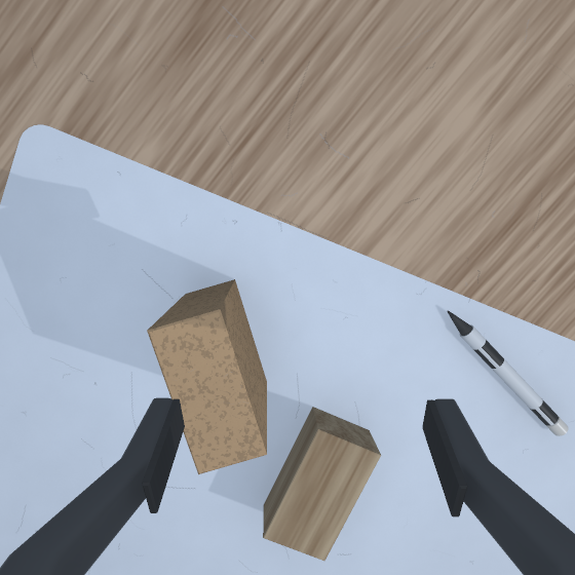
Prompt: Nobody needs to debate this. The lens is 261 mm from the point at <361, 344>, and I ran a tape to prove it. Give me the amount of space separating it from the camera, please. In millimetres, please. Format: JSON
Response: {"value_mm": 261}

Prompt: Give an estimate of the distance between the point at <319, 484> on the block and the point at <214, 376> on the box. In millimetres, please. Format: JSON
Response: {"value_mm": 114}

